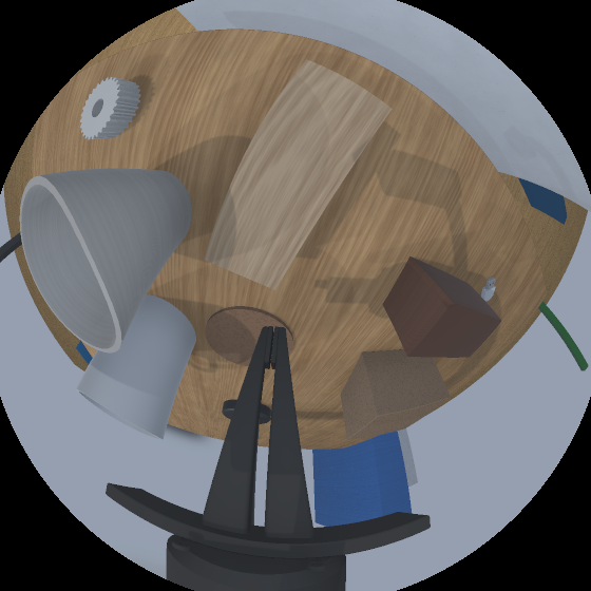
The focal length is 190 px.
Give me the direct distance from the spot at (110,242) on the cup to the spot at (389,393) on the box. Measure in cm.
~22.1 centimetres
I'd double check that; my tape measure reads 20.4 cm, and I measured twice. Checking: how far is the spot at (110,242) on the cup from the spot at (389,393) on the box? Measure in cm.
20.4 centimetres
